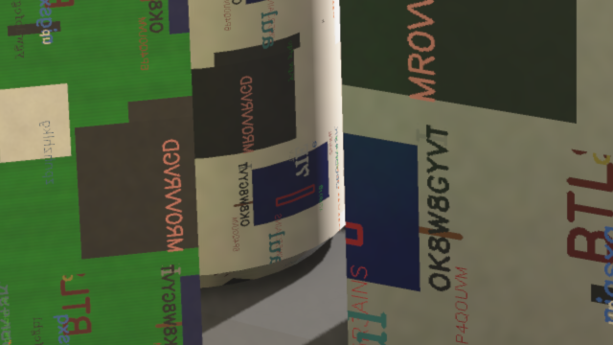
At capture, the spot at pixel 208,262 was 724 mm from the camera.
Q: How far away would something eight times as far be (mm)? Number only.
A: 5792
